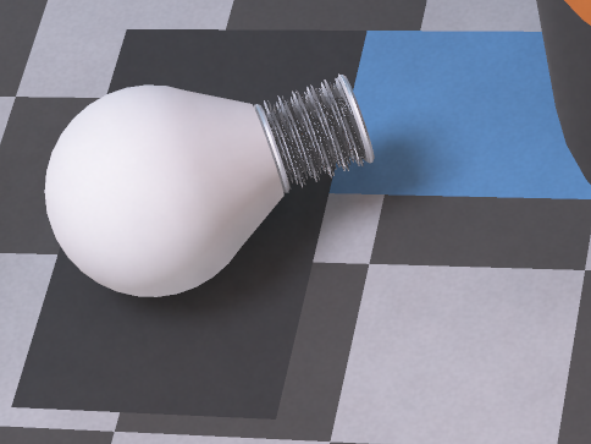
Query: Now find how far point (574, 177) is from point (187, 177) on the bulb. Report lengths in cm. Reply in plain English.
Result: I get 5.9 cm.
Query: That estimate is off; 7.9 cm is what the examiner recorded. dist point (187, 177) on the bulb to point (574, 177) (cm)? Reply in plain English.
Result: It's 7.9 cm.
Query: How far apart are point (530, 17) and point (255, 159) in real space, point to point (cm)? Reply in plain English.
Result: It comes to 8 cm.
